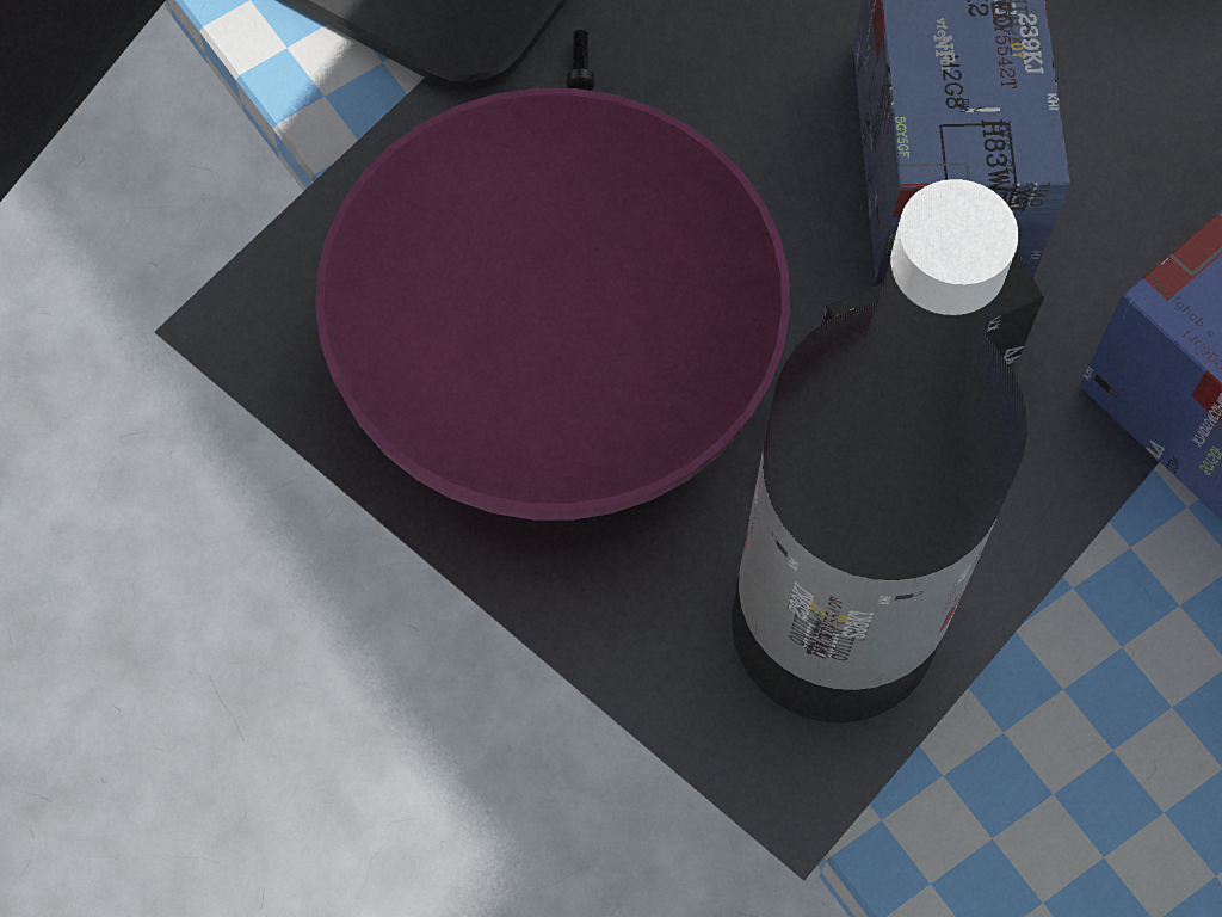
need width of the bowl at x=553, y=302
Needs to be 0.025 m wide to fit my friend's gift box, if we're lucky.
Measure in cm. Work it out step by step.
Depth: about 85.2 cm
Edges: (315, 304), (789, 304)
Span in the image = 789 - 315 = 474 px
Focal length: about 2360 px
Actual span = depth * span in the image / focal length = 85.2 * 474 / 2360 = 17.1 cm
